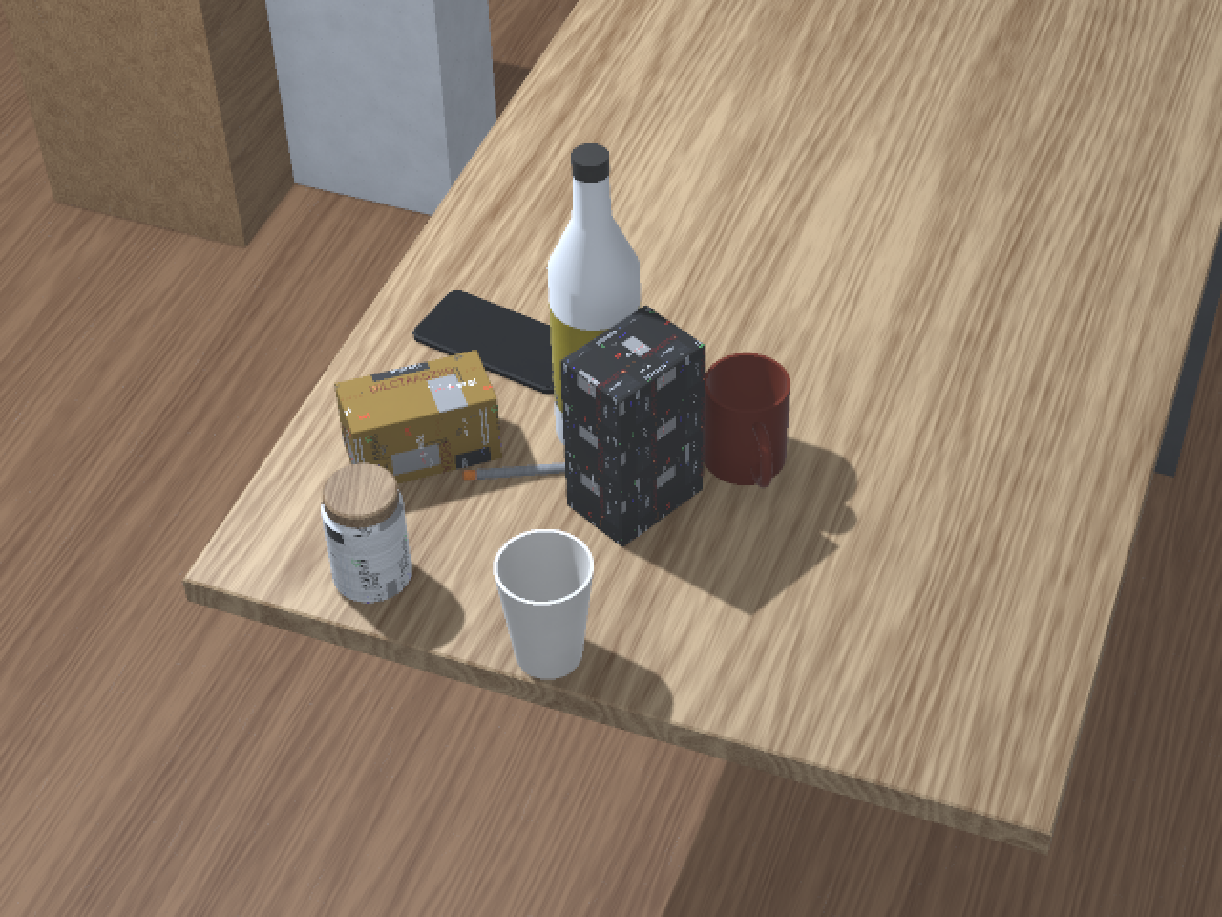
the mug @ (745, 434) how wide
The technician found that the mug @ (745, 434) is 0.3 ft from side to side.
0.3 ft.
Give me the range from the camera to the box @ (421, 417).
7.7 ft.
